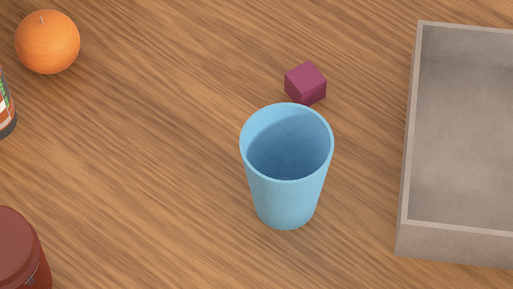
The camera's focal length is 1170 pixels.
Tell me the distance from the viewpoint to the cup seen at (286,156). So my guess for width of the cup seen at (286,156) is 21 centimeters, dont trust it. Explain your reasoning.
Real size ≈ 7.9 cm
Endpoints: (240, 151), (324, 178)
Apparent size = sqrt((324 - 240)^2 + (178 - 151)^2) = 88 px
Depth = focal length * real size / apparent size = 1170 * 7.9 / 88 = 105.0 cm
